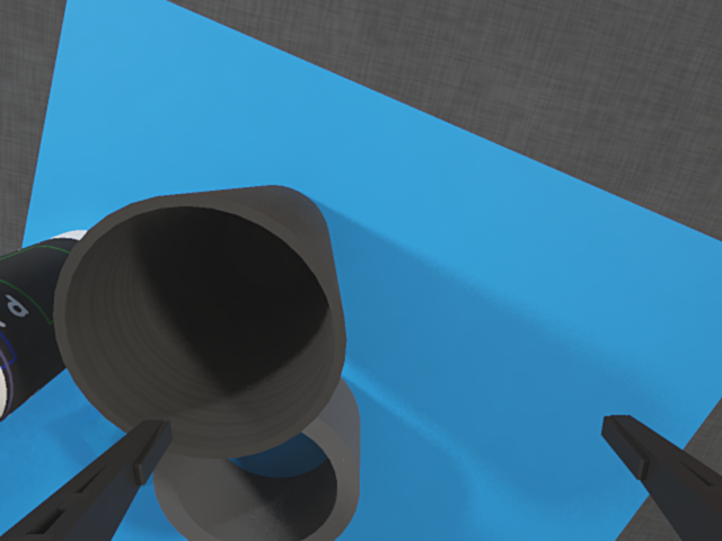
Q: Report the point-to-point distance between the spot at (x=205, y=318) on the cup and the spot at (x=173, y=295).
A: Roughly 1.8 cm
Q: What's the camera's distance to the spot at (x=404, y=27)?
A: Roughly 19.8 cm
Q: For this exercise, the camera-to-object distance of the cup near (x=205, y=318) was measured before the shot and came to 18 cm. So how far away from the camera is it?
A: 18 cm
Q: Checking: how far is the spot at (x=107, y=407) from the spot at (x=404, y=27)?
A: Roughly 17.9 cm
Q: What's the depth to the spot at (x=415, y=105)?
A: Roughly 20.2 cm
